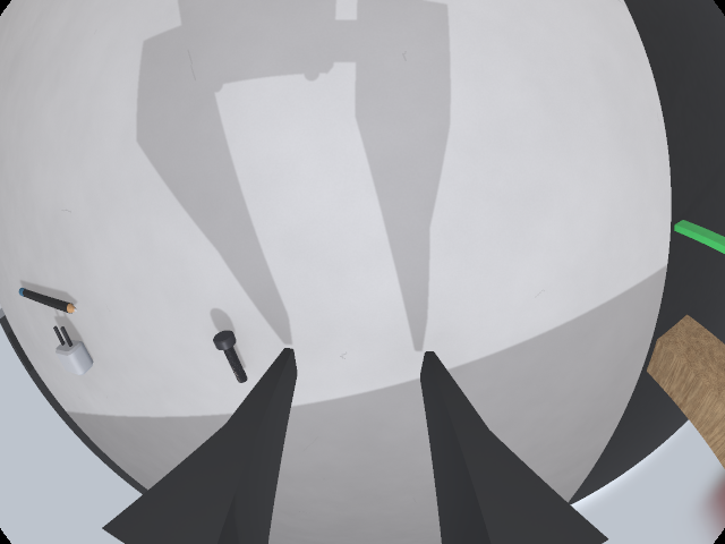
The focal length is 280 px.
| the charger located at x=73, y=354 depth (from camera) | 12.6 centimeters |
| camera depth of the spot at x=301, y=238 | 10.8 centimeters |
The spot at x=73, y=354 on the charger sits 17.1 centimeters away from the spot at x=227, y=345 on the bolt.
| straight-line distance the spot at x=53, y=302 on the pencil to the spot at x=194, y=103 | 20.6 centimeters |
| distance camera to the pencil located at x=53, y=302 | 12.1 centimeters |
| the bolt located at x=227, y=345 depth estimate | 11.8 centimeters |
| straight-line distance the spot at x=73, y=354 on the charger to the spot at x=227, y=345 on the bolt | 17.1 centimeters |
